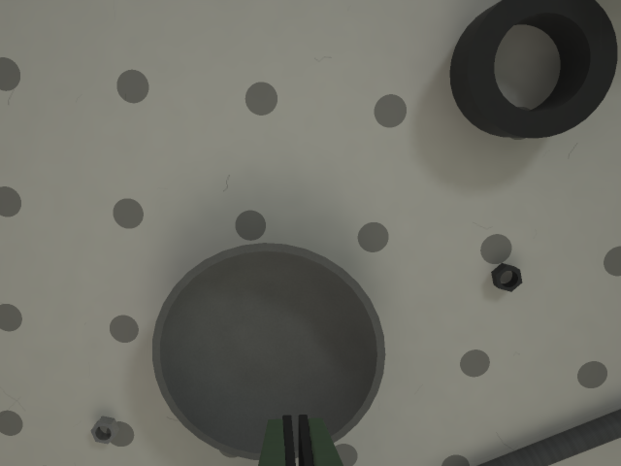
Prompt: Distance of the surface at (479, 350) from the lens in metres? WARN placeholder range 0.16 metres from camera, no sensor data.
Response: 0.217

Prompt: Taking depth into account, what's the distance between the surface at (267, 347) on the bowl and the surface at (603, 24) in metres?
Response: 0.167

